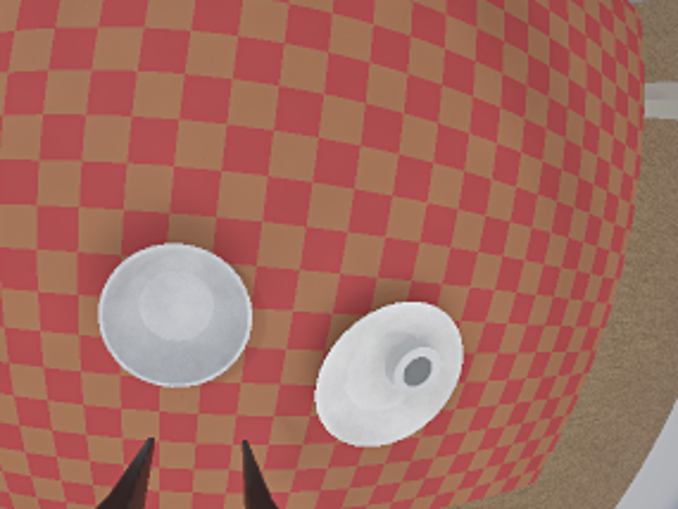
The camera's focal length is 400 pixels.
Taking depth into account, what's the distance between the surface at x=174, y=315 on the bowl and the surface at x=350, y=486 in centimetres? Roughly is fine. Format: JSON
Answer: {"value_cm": 29}
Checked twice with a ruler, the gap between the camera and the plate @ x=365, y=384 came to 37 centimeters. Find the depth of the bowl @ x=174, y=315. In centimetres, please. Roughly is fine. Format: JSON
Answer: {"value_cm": 29}
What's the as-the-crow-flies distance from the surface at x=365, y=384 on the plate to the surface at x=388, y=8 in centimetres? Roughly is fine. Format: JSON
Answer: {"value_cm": 34}
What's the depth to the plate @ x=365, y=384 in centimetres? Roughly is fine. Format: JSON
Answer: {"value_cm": 37}
